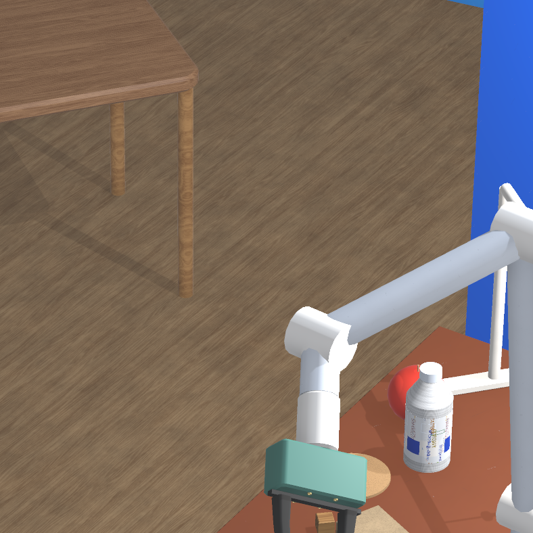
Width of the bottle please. Roughly 6 cm
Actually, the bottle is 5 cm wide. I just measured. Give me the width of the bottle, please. 5 cm
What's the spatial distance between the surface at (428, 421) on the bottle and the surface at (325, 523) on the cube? Roughly 17 cm
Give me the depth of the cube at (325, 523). Roughly 332 cm
